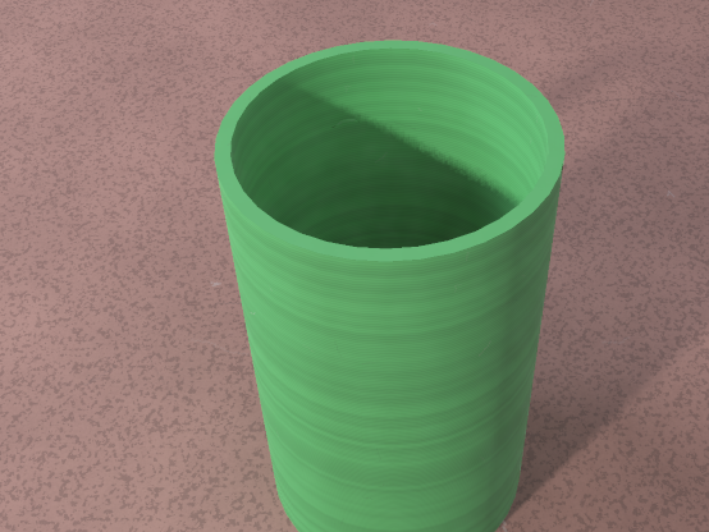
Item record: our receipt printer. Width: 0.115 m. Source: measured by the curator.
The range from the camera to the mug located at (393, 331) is 0.175 m.
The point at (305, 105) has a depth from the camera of 0.209 m.
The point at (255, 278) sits 0.182 m from the camera.
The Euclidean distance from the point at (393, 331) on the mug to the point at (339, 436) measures 0.037 m.
